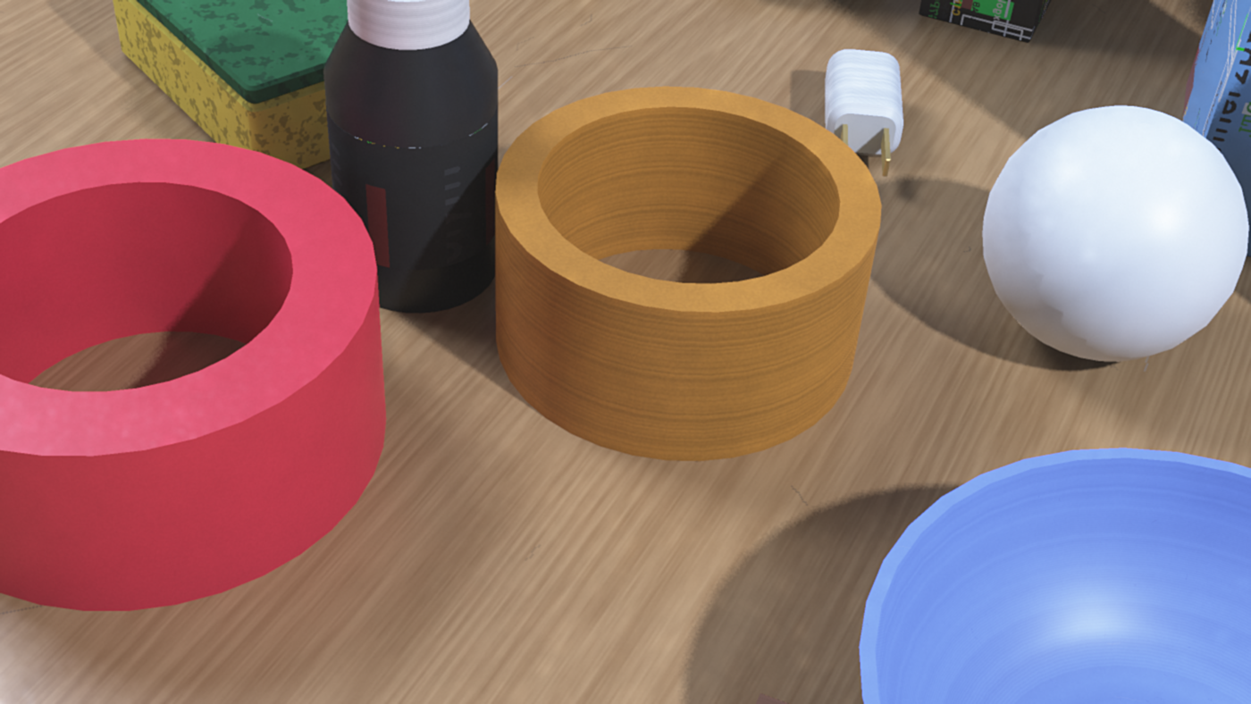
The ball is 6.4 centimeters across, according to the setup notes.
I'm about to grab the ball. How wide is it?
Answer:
6.4 centimeters.
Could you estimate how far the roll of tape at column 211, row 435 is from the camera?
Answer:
32.4 centimeters.
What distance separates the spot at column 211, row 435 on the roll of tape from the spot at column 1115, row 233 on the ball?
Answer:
21.6 centimeters.
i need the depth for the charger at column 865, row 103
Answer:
48.7 centimeters.
